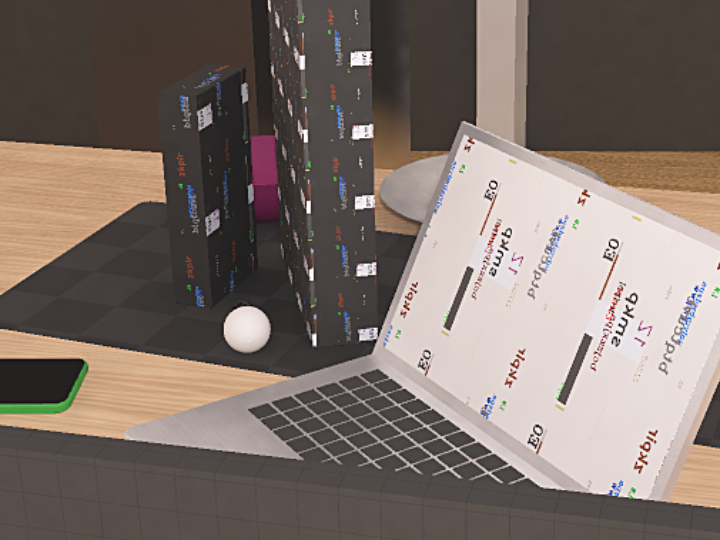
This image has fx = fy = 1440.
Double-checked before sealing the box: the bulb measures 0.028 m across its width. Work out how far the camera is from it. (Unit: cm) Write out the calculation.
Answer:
Physical size ≈ 2.8 cm (as stated)
Opposite edges: (227, 317), (266, 341)
Apparent size = √((266 - 227)² + (341 - 317)²) = 46 px
Depth = focal length × physical size / apparent size = 1440 × 2.8 / 46 = 87.7 cm
